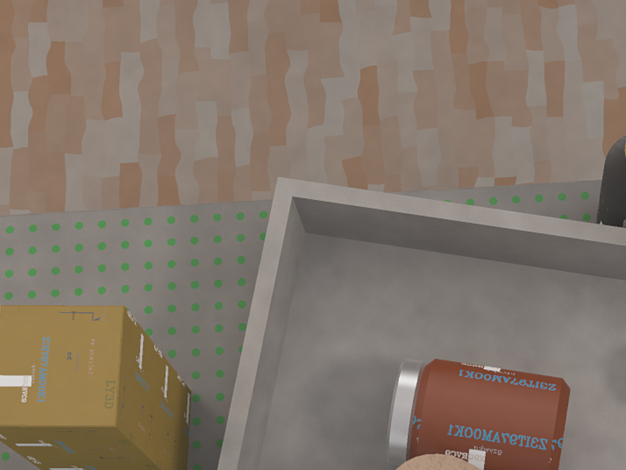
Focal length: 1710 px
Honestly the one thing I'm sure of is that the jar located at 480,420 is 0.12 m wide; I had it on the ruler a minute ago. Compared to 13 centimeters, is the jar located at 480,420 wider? Nope.
